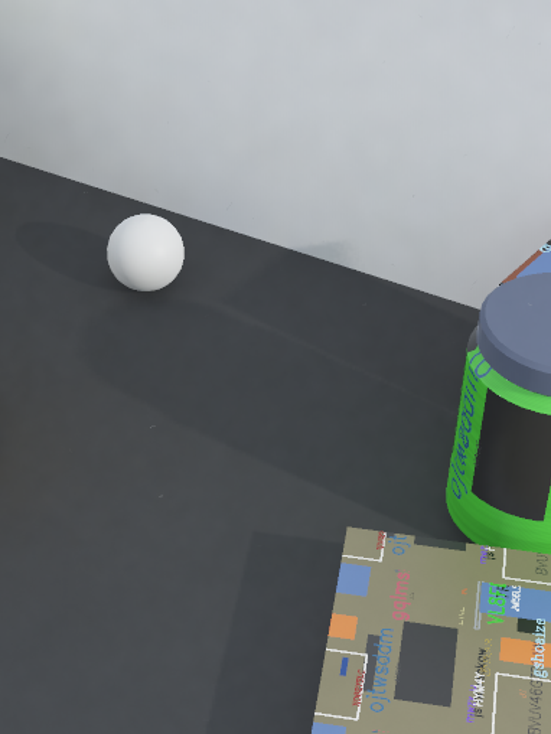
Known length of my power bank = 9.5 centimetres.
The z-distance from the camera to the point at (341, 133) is 88.1 centimetres.
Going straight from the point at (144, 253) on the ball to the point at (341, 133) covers 11.7 centimetres.
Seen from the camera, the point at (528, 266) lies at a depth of 78.9 centimetres.
